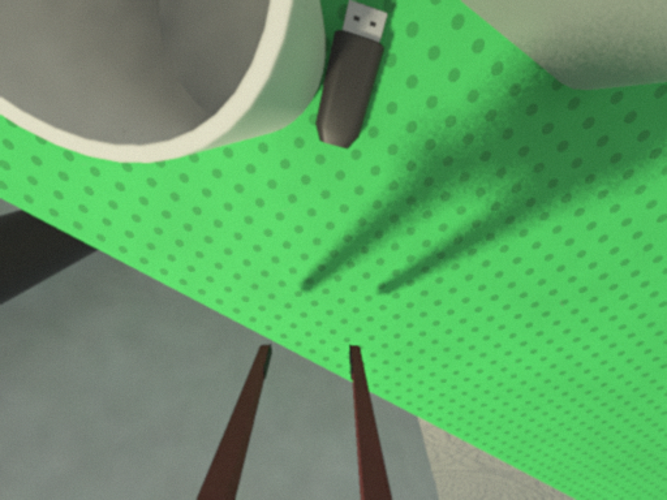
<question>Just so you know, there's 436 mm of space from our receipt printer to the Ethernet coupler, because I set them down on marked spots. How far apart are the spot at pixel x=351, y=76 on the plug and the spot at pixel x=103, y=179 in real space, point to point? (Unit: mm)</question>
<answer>Around 128 millimeters</answer>
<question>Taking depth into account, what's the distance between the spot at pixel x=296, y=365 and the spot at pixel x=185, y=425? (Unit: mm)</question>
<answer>Around 268 millimeters</answer>
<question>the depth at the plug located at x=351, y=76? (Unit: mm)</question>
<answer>Around 97 millimeters</answer>
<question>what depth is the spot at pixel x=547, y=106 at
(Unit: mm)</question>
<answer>Around 110 millimeters</answer>
